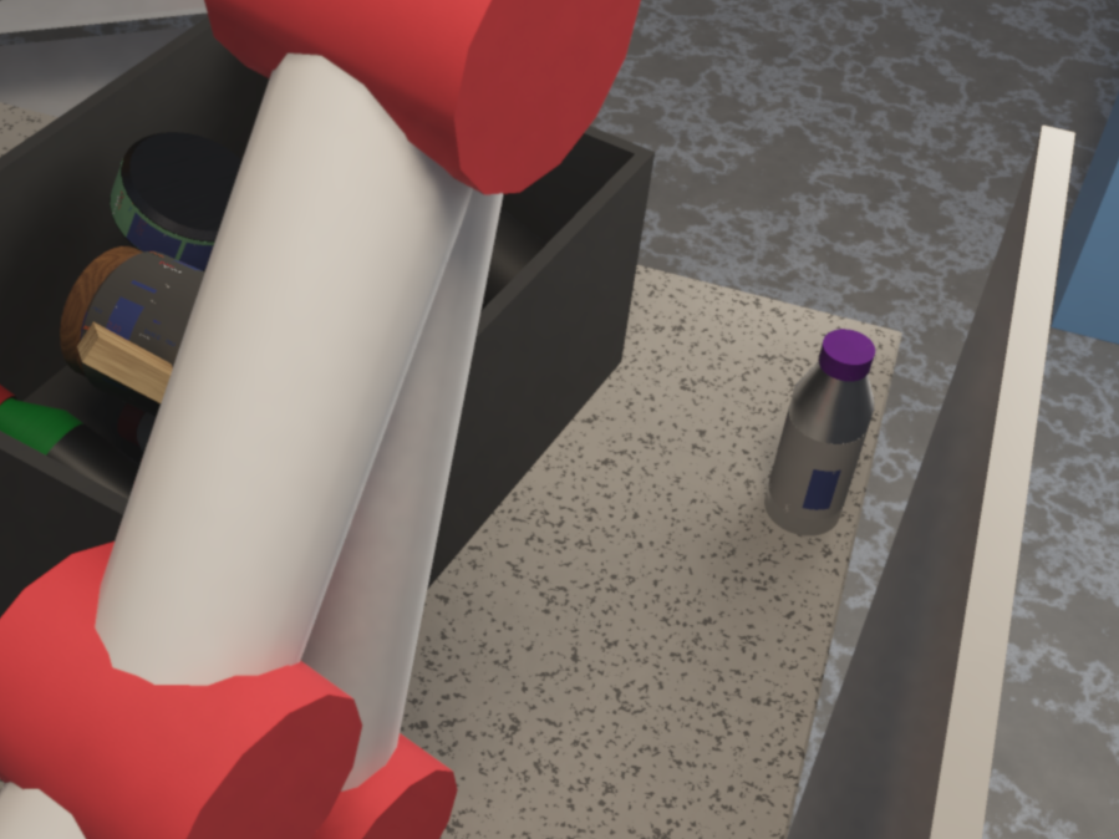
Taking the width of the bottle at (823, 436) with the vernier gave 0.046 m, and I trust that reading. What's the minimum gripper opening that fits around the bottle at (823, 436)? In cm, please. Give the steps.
True size ≈ 4.6 cm (your figure)
Answer: 4.6 cm
